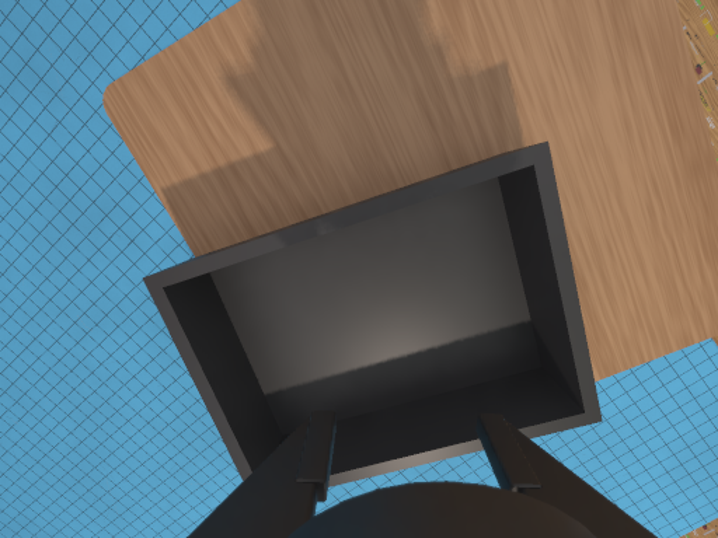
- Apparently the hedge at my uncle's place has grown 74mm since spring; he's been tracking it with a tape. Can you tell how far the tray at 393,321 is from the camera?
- 210mm
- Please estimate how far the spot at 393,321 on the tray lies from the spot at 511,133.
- 127mm
